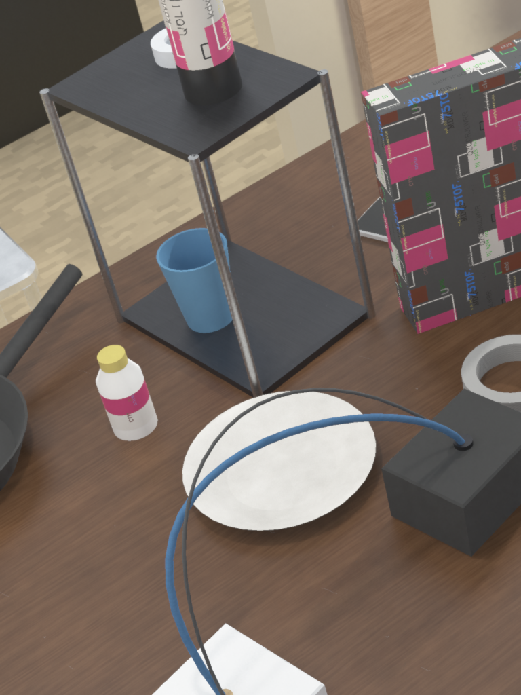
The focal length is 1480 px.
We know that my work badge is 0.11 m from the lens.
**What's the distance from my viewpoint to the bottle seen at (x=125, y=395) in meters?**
approx. 1.55 m

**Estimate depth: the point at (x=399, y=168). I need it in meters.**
approx. 1.49 m

